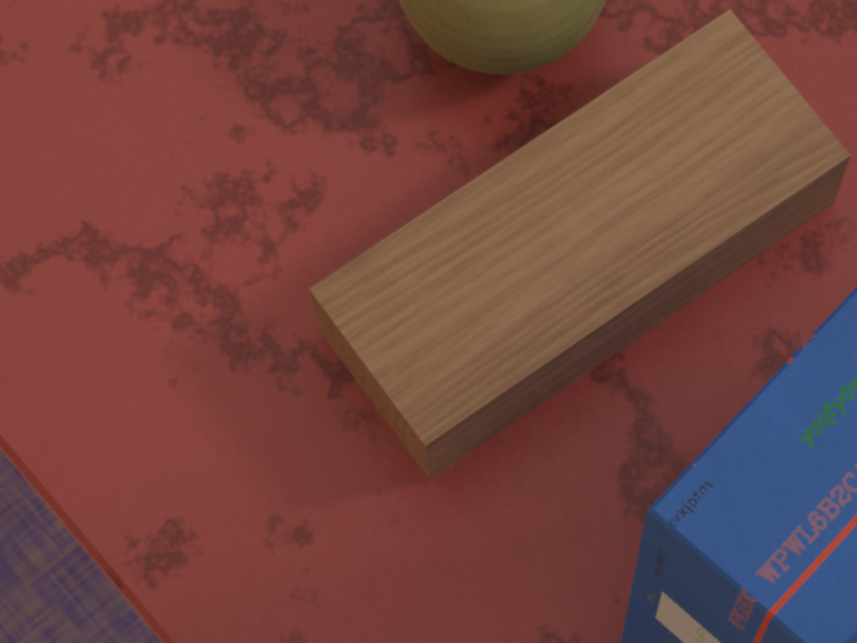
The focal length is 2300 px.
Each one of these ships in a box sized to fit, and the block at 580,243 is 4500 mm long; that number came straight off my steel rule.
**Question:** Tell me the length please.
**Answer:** It looks closer to 134 mm, so I'd double-check that 4500 mm.

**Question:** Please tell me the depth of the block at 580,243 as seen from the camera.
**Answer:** 572 mm

